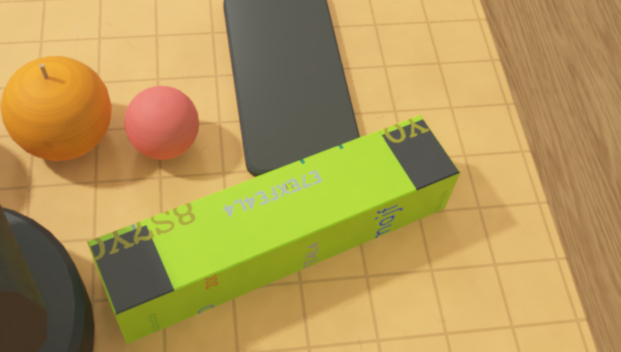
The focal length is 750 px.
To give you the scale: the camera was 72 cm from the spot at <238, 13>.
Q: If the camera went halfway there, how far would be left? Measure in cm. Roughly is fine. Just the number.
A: 36
